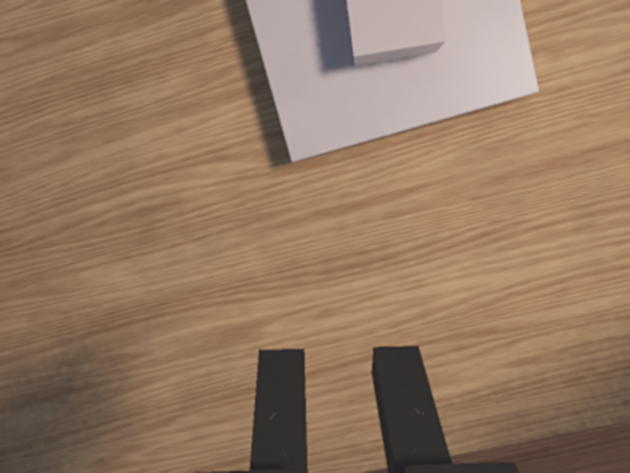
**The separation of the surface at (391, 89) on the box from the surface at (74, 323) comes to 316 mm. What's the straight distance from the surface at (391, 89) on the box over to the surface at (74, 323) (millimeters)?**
316 mm.

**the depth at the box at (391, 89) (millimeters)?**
Approximately 352 mm.

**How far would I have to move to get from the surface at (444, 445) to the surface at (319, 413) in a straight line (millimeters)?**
Approximately 335 mm.

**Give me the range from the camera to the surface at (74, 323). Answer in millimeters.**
Approximately 438 mm.

